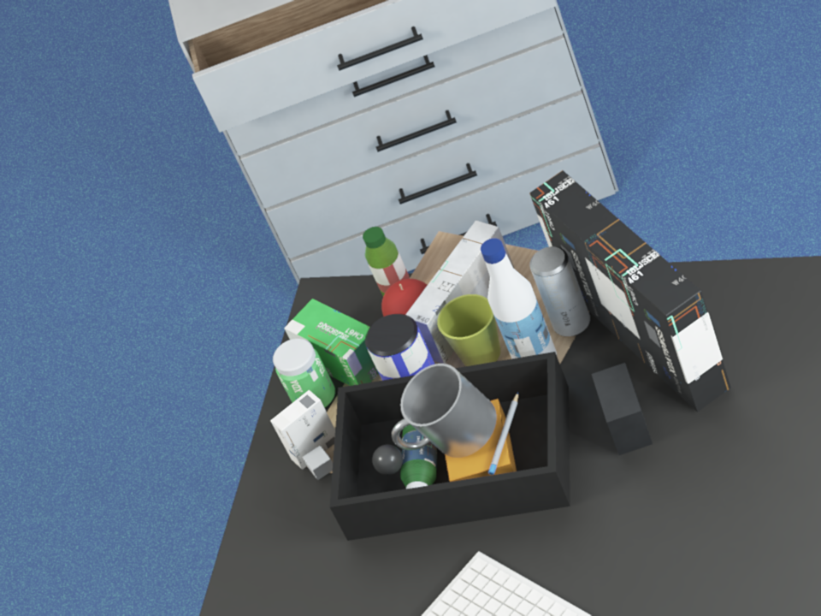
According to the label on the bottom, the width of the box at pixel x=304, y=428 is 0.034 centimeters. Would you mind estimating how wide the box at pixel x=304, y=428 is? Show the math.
0.034 centimeters can't be right, so I'll go by the picture.
Distance ~ 318.8 cm
Endpoints: (285, 445), (326, 413)
Size in pixels = sqrt((326 - 285)**2 + (445 - 413)**2) = 52 px
Focal length ~ 2390 px
True size = distance * size in pixels / focal length = 318.8 * 52 / 2390 = 6.9 cm
